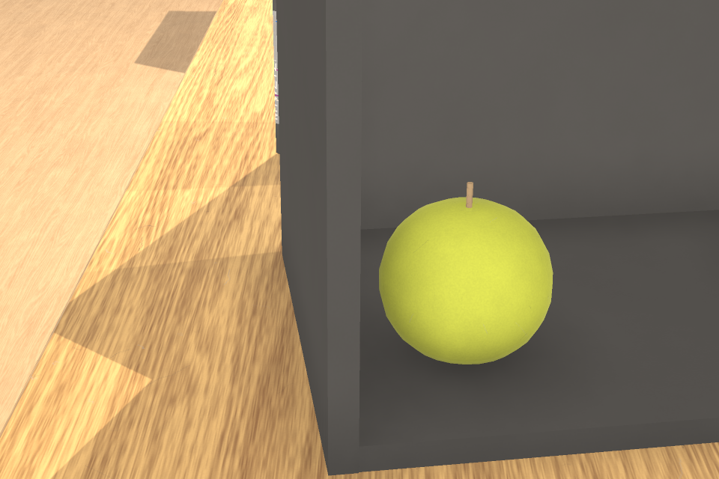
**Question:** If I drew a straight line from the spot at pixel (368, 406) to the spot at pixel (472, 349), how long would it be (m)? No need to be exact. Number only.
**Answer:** 0.05

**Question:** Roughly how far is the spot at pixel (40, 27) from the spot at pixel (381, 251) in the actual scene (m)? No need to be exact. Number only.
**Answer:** 3.17

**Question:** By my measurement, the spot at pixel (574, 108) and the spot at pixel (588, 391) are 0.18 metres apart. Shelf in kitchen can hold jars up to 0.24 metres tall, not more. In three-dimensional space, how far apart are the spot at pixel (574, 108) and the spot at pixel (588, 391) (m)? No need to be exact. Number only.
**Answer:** 0.18

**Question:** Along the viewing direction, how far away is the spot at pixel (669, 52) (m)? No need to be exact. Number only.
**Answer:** 0.58

